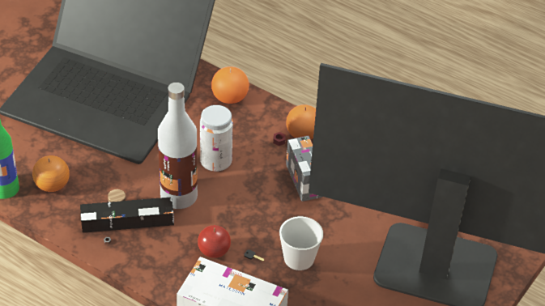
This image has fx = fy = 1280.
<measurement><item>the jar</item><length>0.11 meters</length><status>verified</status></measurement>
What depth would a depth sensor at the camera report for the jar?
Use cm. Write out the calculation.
Actual size = 11.0 cm (from the question)
Edges: (216, 105), (216, 170)
Size in pixels = 170 − 105 = 65 px
Distance from the camera = focal length × actual size / size in pixels = 1280 × 11.0 / 65 = 216.6 cm
